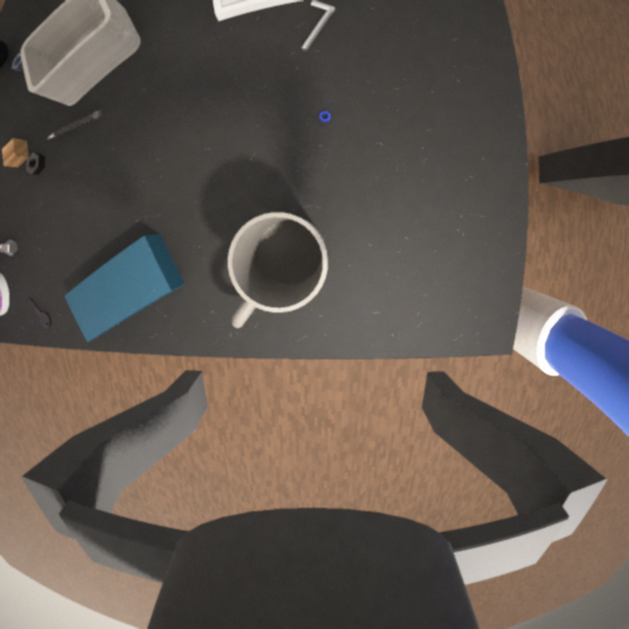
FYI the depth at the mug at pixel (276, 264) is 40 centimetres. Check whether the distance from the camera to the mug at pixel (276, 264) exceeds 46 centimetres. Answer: nope
